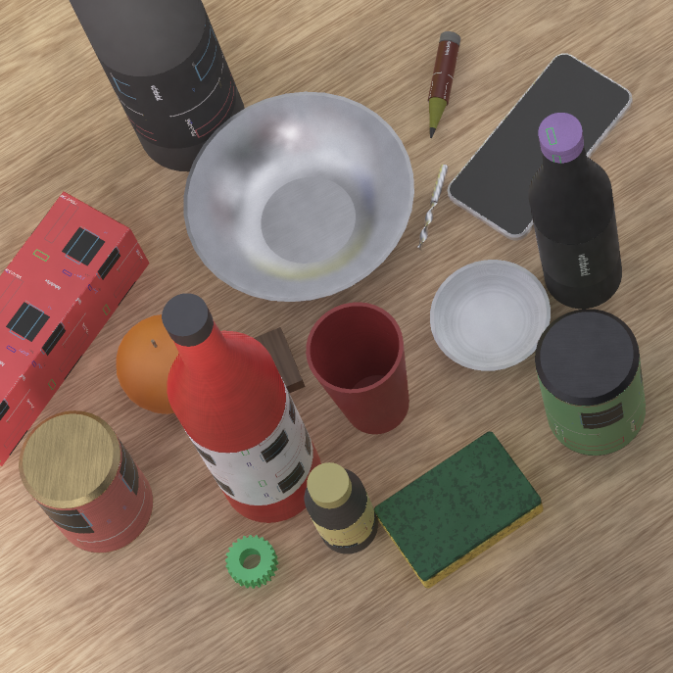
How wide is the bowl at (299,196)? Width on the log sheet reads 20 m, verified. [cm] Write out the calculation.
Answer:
20 m can't be right, so I'll go by the picture.
Depth ≈ 186.1 cm
Opposite edges: (183, 196), (412, 196)
Size in the image = 412 - 183 = 229 px
Focal length ≈ 2420 px
Actual size = depth · size in the image / focal length = 186.1 · 229 / 2420 = 17.6 cm
